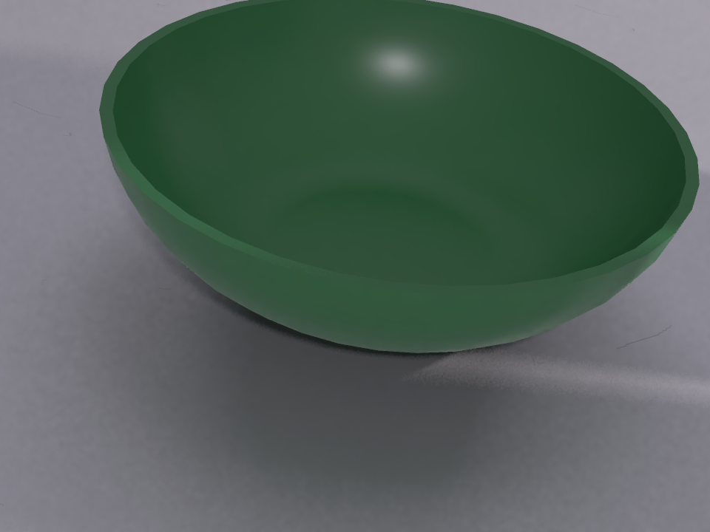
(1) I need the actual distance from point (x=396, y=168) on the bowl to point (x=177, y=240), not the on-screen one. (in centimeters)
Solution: 10.2 centimetres
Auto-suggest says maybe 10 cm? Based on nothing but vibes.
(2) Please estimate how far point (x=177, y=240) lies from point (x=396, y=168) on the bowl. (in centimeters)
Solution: 10.2 centimetres
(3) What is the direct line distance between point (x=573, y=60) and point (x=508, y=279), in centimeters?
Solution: 6.5 centimetres
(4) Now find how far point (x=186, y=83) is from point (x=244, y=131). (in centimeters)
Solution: 2 centimetres
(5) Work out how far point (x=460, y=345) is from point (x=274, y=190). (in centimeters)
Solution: 8.9 centimetres
